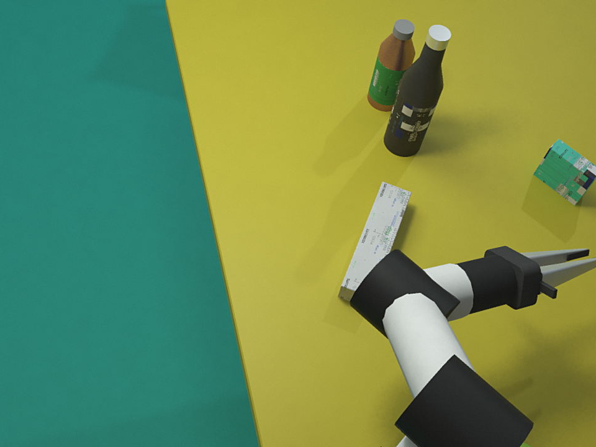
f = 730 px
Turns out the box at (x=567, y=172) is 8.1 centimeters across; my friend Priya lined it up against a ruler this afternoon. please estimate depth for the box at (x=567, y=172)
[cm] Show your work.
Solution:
Actual size = 8.1 cm (as stated)
Opposite edges: (545, 155), (588, 188)
Size in pixels = √((588 − 545)² + (188 − 155)²) = 54 px
Distance = focal length × actual size ÷ size in pixels = 730 × 8.1 ÷ 54 = 109.5 cm
